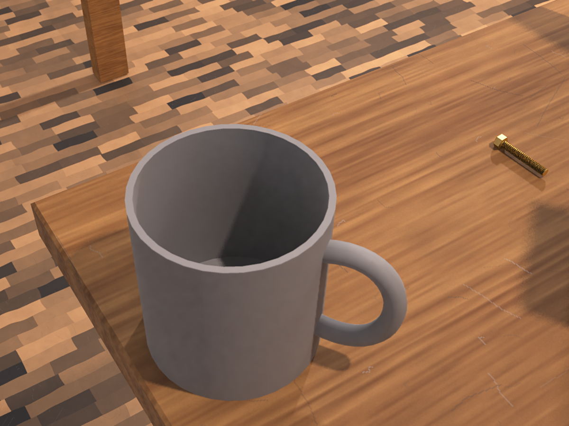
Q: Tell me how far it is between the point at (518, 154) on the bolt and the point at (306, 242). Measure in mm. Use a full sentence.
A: Between the point at (518, 154) on the bolt and the point at (306, 242), the distance is 219 mm.
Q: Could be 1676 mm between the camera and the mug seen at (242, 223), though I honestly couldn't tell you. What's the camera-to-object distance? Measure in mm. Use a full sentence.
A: The depth of the mug seen at (242, 223) is 391 mm.
